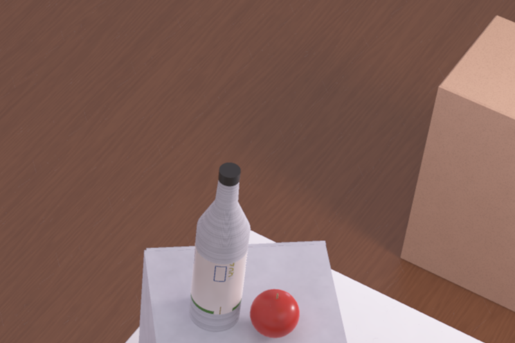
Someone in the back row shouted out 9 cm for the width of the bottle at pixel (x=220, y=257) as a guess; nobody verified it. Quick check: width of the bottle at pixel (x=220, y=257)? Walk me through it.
Distance ~ 249.8 cm
Edges: (195, 244), (247, 249)
Span in pixels = sqrt((247 - 195)**2 + (249 - 244)**2) = 52 px
Focal length ~ 1760 px
True span = distance * span in pixels / focal length = 249.8 * 52 / 1760 = 7.4 cm
